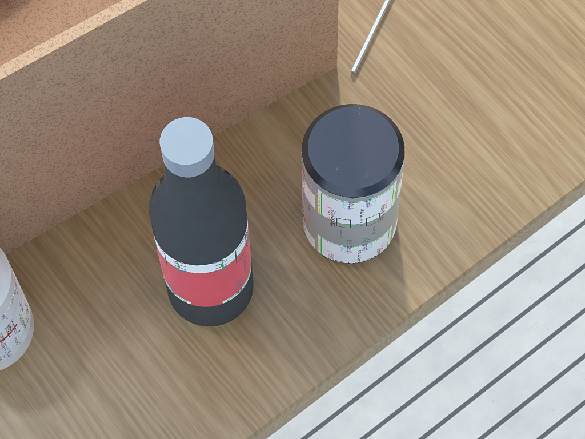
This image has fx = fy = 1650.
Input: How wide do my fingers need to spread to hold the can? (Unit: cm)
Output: 6.4
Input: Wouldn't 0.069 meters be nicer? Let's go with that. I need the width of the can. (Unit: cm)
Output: 6.4
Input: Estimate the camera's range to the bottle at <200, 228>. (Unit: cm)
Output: 99.2
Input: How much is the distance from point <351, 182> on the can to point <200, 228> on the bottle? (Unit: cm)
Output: 10.8
